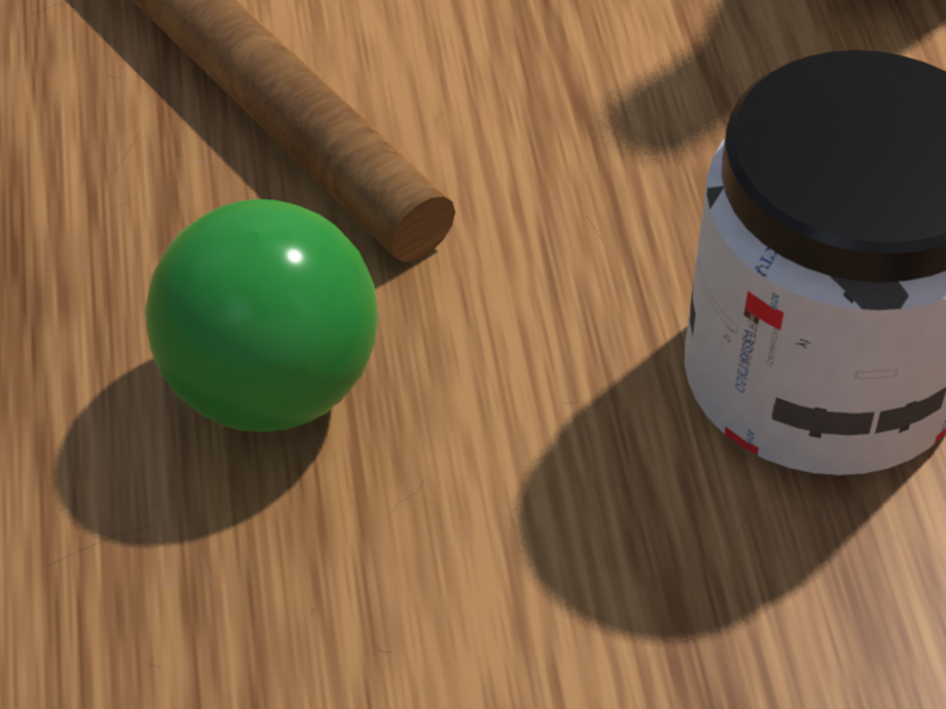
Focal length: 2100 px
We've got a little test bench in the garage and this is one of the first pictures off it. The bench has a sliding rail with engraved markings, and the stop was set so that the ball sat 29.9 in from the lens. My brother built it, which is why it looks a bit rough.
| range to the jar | 28.3 in. |
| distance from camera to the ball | 29.9 in. |
